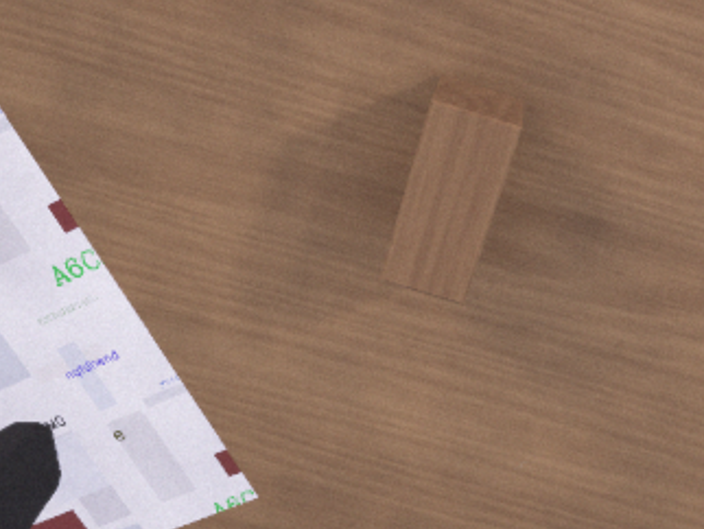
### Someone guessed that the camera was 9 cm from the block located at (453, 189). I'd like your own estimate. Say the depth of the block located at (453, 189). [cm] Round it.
33 cm

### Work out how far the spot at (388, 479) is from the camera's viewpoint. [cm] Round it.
43 cm

